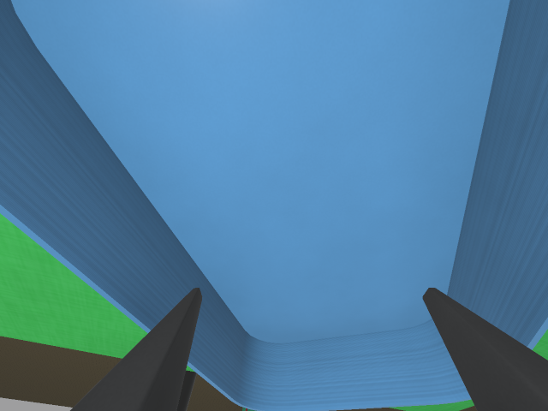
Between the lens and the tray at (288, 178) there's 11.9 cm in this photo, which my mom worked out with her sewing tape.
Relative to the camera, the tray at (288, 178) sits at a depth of 11.9 cm.
